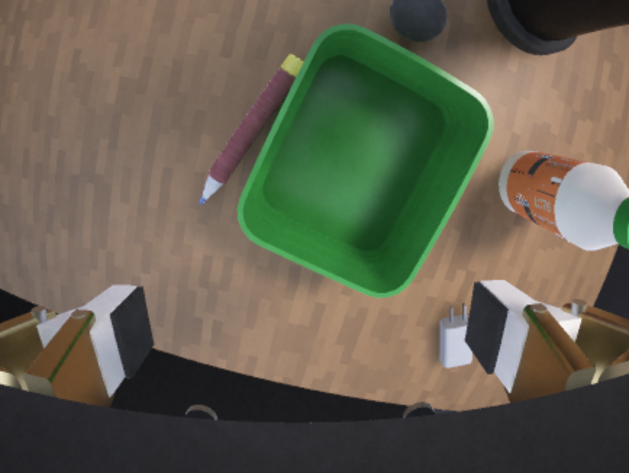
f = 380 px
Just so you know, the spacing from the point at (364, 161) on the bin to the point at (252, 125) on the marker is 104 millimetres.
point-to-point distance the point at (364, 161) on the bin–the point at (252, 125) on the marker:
104 millimetres.
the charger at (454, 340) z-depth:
362 millimetres.
